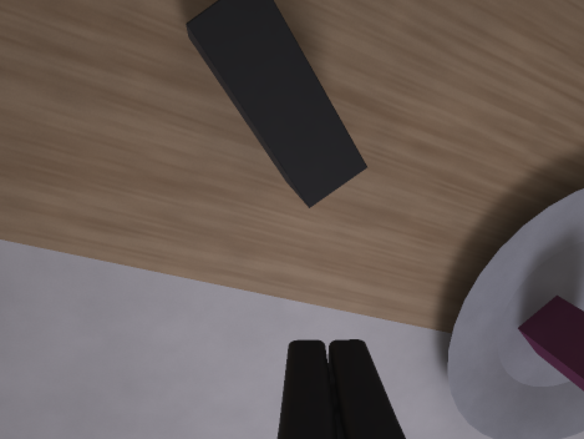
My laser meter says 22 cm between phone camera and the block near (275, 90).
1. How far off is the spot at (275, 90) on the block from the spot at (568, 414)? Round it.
About 51 cm.
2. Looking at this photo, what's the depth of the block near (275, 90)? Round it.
22 cm.
